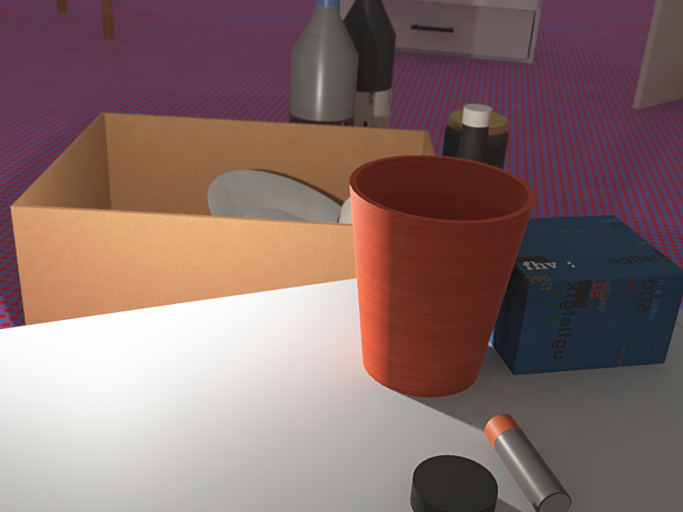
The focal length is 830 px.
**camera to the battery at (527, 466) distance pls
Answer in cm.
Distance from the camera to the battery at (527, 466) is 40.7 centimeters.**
40.7

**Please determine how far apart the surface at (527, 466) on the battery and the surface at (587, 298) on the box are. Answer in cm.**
12.7

